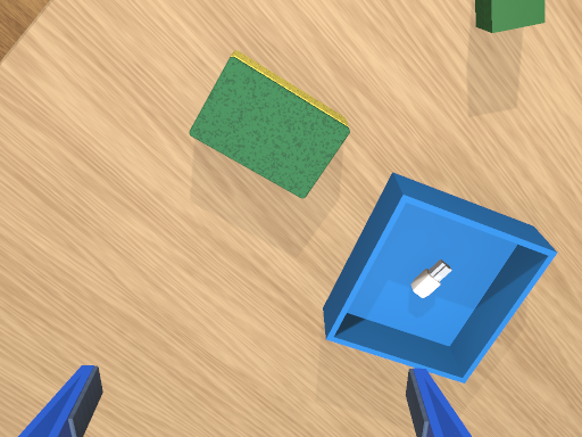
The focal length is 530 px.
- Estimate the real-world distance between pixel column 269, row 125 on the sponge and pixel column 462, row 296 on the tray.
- Looks like 23.8 cm.
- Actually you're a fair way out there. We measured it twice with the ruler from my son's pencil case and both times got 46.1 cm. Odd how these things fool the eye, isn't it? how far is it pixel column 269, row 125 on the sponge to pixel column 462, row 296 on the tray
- 46.1 cm, going by the figure you gave.
